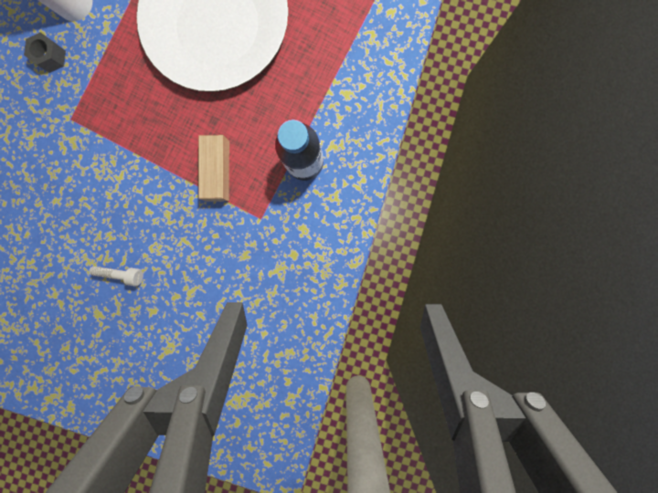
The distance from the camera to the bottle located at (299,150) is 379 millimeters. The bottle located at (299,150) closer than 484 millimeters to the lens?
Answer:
yes
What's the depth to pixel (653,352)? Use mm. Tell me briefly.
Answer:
295 millimeters from the camera.
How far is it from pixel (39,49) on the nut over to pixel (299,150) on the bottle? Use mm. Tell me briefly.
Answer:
471 millimeters
